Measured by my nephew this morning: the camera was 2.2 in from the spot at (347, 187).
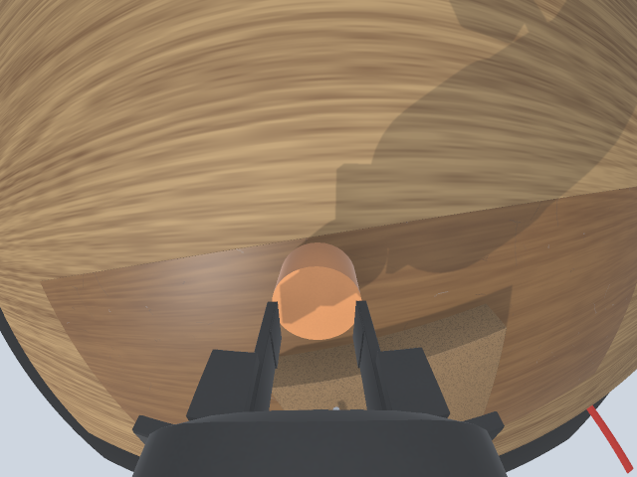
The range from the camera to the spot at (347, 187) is 2.2 in.
